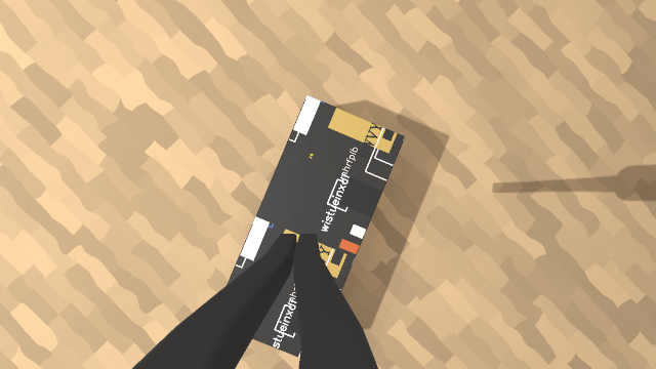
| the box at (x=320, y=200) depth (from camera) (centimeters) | 26.7 |
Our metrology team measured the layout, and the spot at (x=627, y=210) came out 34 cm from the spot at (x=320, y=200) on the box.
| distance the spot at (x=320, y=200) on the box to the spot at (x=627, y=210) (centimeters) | 34 |
